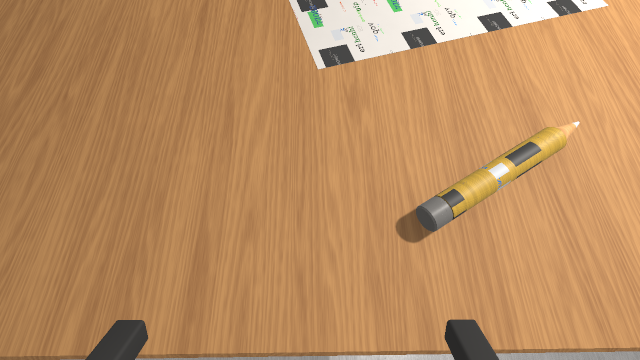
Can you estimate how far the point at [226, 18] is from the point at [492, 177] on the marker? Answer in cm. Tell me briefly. About 25.6 cm.
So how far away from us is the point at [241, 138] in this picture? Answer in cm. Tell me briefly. Around 23.6 cm.
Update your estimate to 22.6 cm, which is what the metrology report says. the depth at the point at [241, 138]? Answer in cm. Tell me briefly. Depth: 22.6 cm.
